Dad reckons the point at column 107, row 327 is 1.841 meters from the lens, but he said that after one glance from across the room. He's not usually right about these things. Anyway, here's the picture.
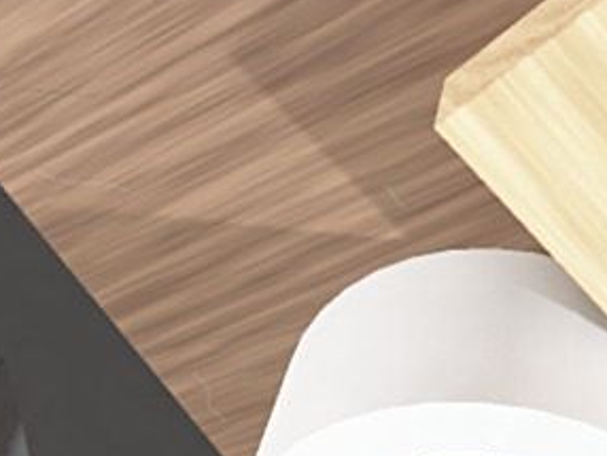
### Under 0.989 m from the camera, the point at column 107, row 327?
No.

